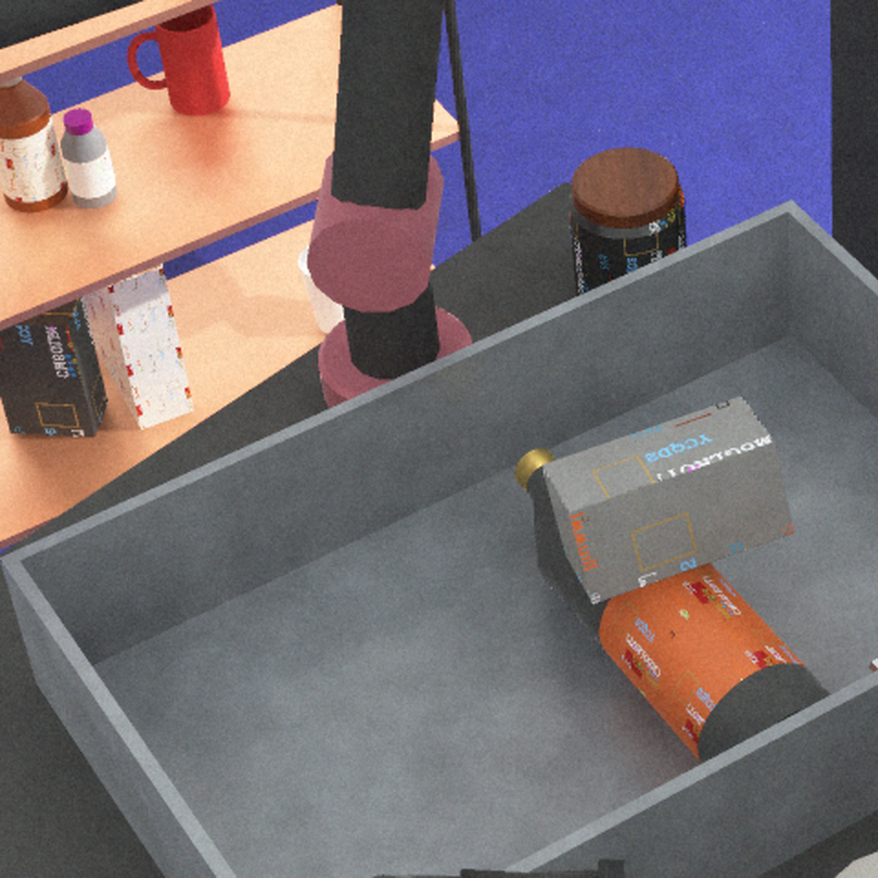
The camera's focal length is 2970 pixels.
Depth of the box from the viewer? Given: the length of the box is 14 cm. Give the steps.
Real size = 14.0 cm (as stated)
Edge pixels: (561, 536), (777, 461)
Size in pixels = sqrt((777 - 561)^2 + (536 - 461)^2) = 229 px
Distance = focal length * real size / size in pixels = 2970 * 14.0 / 229 = 181.6 cm
